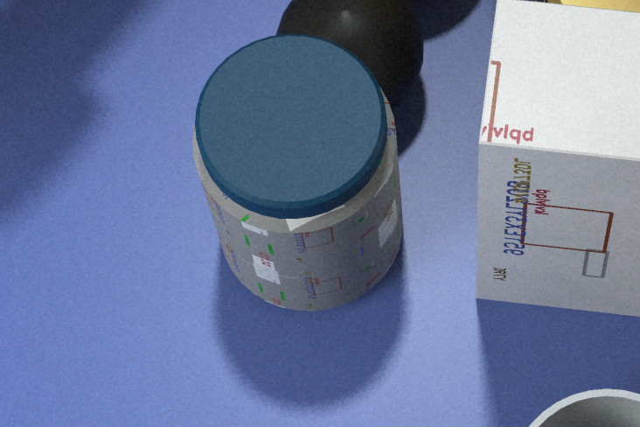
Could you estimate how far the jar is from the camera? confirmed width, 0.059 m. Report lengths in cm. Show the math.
Actual size ~ 5.9 cm (from the question)
Edge pixels: (207, 202), (396, 141)
Size in pixels = sqrt((396 - 207)**2 + (202 - 141)**2) = 199 px
Focal length ~ 1970 px
Distance from the camera = focal length * actual size / size in pixels = 1970 * 5.9 / 199 = 58.4 cm
